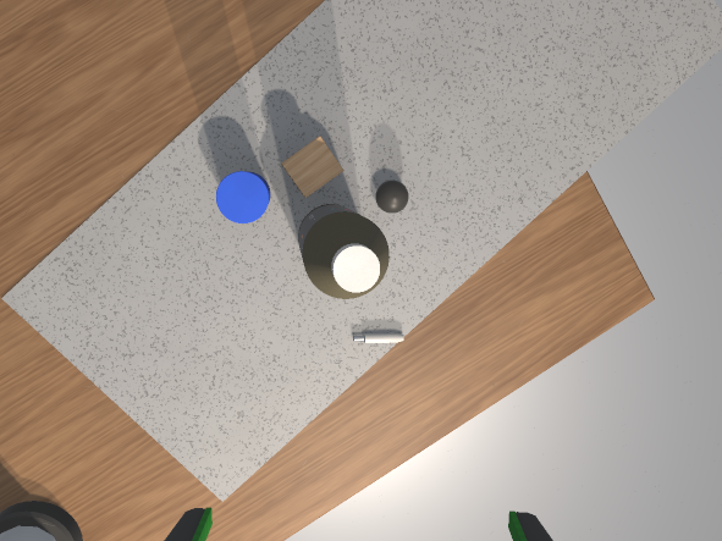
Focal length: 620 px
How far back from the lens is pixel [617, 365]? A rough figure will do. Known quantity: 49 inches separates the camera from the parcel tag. Approximately 67 inches
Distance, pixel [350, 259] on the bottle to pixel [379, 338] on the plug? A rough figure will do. Approximately 9 inches
